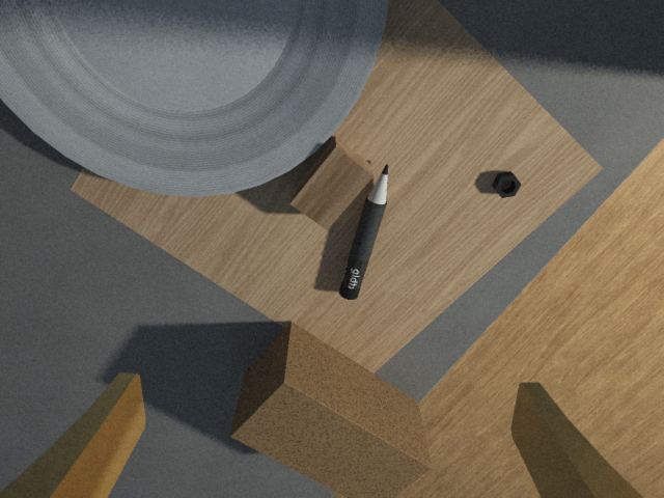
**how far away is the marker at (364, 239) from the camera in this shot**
0.35 m

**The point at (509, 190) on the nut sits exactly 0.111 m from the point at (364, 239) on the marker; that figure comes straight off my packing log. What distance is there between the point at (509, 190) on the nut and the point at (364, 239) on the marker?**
0.111 m

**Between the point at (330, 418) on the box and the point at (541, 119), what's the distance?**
0.261 m

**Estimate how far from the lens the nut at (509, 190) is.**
0.346 m

